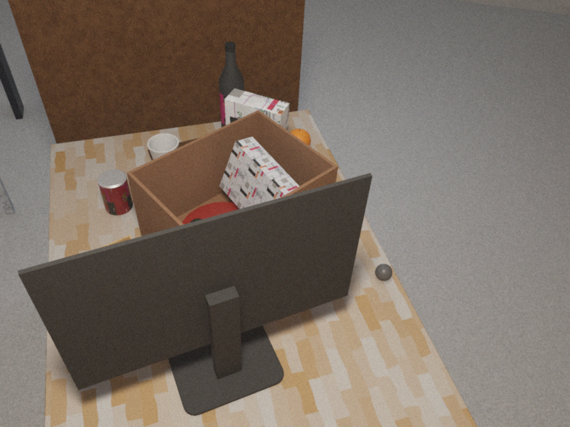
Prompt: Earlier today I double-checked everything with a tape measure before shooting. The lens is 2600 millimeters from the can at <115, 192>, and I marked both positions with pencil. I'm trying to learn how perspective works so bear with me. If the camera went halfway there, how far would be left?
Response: 1300 millimeters

